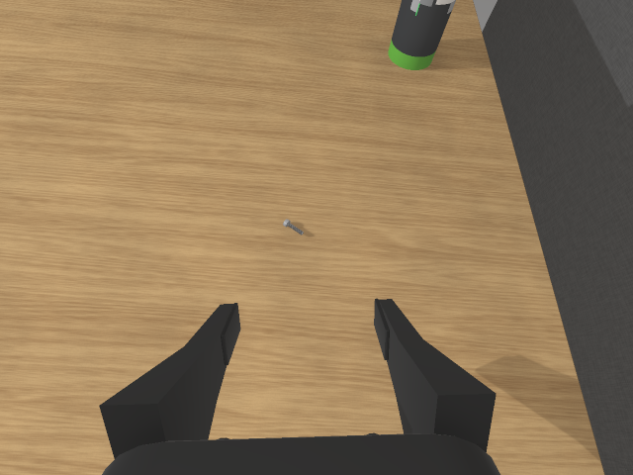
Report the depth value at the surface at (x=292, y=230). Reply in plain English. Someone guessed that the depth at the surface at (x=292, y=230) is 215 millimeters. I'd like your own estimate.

It's roughly 264 millimeters from the lens.

